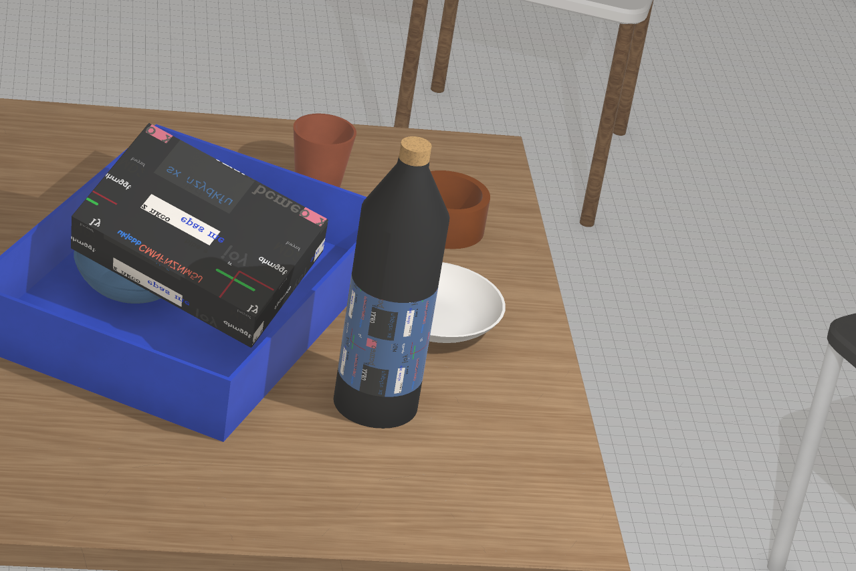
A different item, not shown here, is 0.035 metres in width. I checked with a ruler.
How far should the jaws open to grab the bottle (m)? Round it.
About 0.1 metres.
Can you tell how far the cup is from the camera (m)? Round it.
Somewhere near 2.9 metres.
